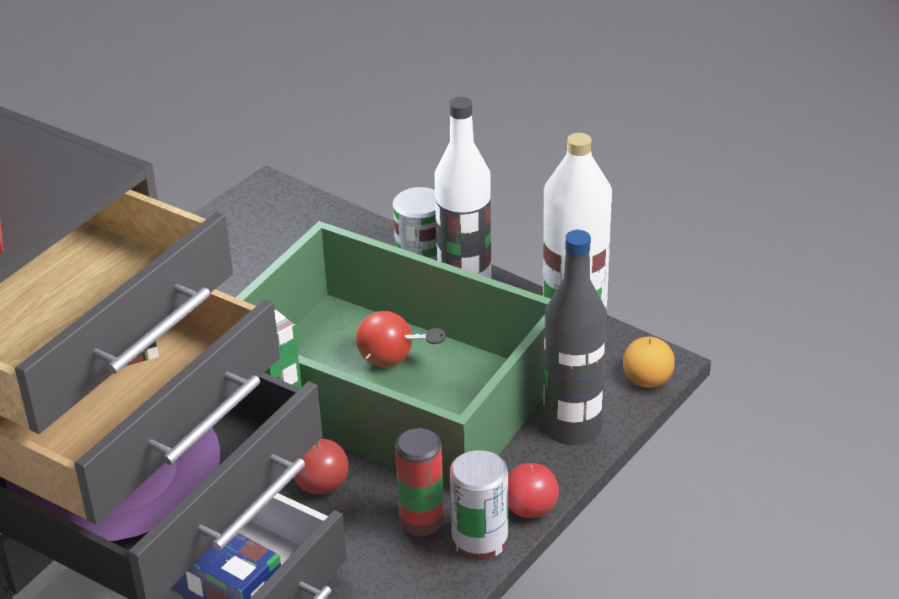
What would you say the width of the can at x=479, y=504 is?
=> 6 cm
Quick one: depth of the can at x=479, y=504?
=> 185 cm
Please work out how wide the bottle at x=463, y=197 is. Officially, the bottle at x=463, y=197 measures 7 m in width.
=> It looks closer to 7 cm, so I'd double-check that 7 m.
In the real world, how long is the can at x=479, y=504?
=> 13 cm
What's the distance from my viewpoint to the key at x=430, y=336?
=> 214 cm
